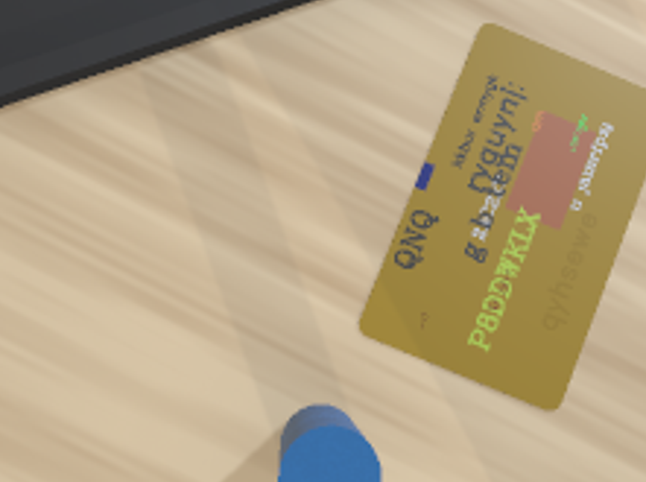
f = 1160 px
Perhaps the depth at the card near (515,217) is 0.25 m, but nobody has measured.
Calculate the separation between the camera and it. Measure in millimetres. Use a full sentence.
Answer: Along the camera's viewing axis, the card near (515,217) is 289 mm out.
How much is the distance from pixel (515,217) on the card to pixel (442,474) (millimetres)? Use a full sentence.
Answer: The segment joining pixel (515,217) on the card and pixel (442,474) has a length of 66 mm.
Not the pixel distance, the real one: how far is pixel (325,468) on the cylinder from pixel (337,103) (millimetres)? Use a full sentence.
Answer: A straight line from pixel (325,468) on the cylinder to pixel (337,103) would be 107 mm long.
